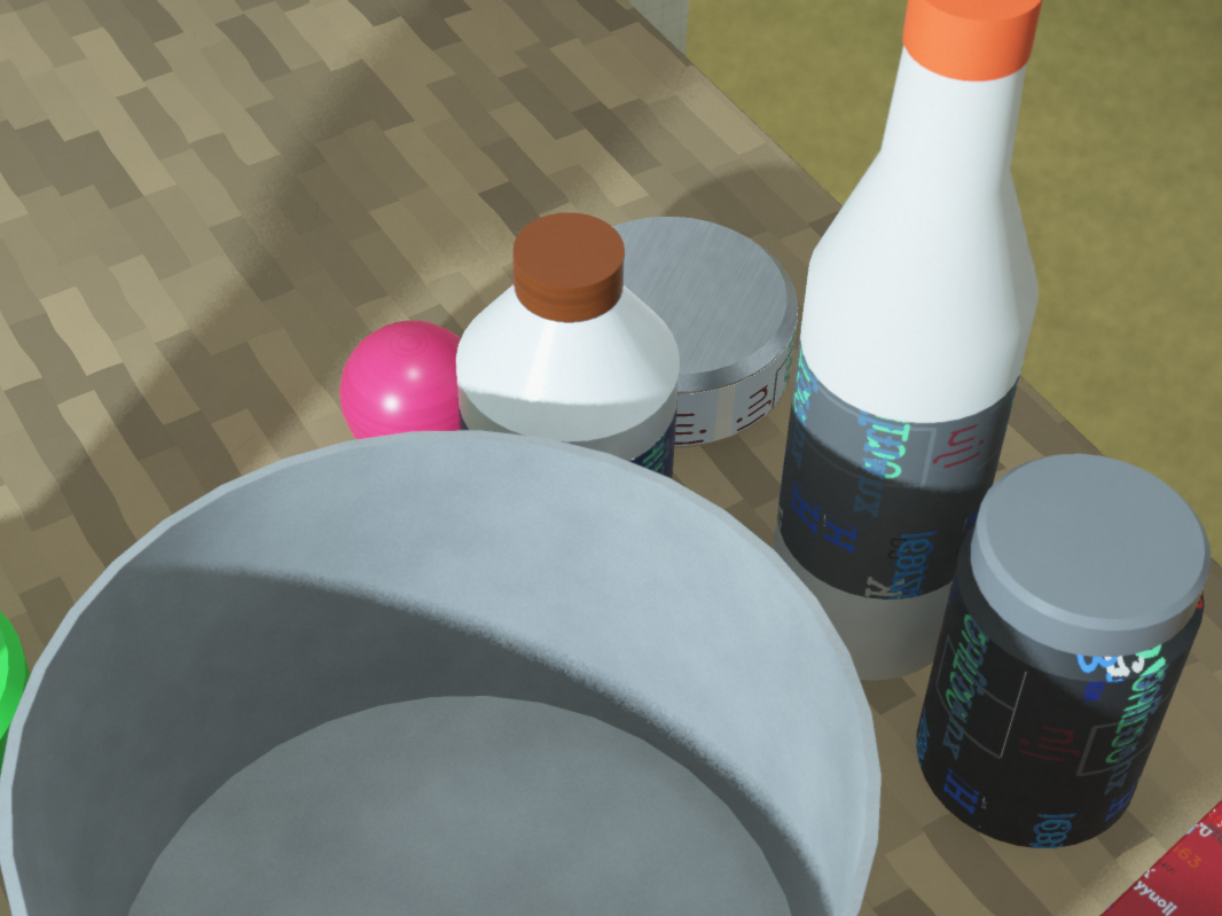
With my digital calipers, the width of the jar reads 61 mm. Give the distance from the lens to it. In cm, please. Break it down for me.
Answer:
True size ≈ 6.1 cm (from the question)
Edge pixels: (947, 606), (1172, 694)
Apparent size = √((1172 − 947)² + (694 − 606)²) = 242 px
Focal length ≈ 2020 px
Depth = focal length × true size / apparent size = 2020 × 6.1 / 242 = 50.9 cm
